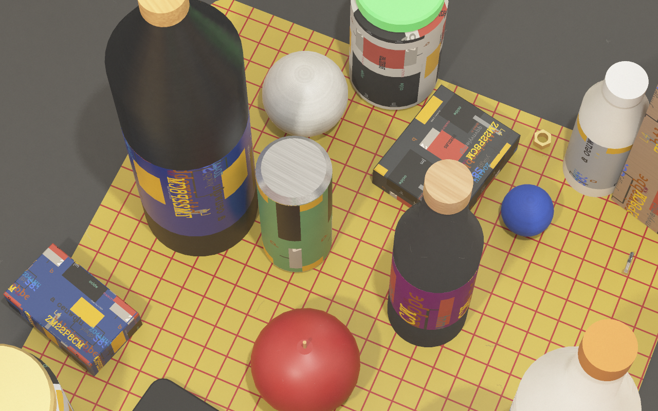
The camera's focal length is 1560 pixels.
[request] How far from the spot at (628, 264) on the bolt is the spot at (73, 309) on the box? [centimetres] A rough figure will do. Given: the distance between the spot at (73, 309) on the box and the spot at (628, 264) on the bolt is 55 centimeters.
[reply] It's 55 centimeters, as stated.
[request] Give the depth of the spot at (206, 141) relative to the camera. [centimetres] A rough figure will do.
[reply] That's 134 centimeters.
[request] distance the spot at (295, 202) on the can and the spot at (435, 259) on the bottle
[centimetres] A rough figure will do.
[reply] I get 14 centimeters.
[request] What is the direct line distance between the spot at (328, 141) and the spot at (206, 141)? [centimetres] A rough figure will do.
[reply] It comes to 30 centimeters.
